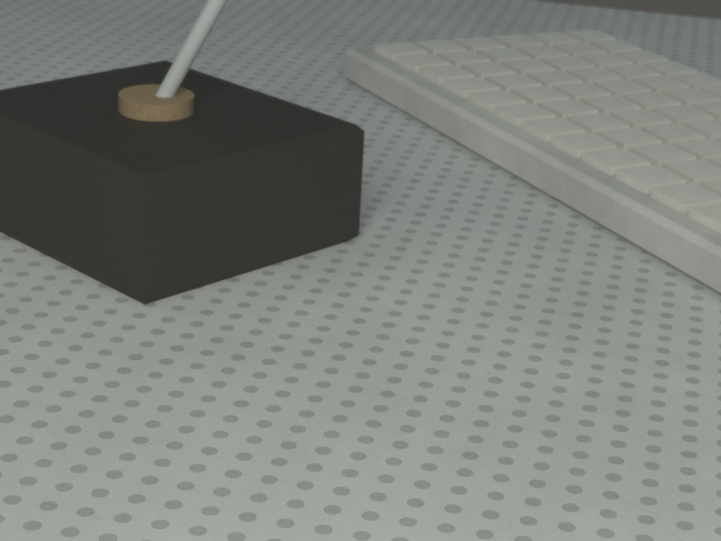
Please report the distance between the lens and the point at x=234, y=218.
Around 43.1 cm.

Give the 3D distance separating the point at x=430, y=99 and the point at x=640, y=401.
Around 22.8 cm.

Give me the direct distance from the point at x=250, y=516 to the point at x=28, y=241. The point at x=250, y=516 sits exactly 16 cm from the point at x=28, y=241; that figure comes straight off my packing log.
16 cm.

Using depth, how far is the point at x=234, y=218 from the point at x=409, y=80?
Around 18.6 cm.

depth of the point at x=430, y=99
Around 57.9 cm.

